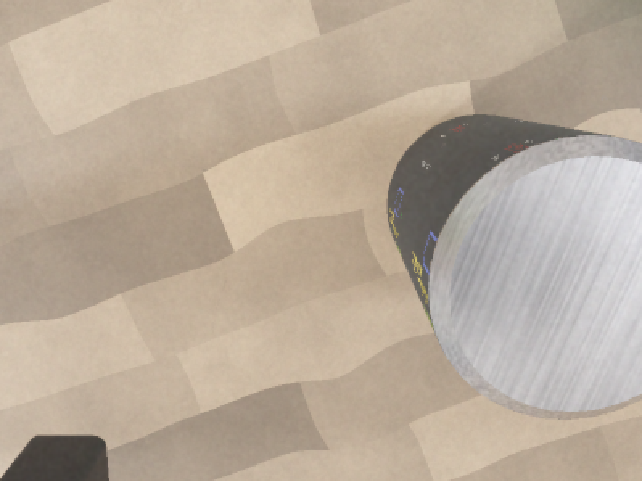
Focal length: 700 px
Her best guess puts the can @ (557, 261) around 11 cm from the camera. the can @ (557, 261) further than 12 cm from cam yes
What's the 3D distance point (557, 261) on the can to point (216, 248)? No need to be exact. 16 cm
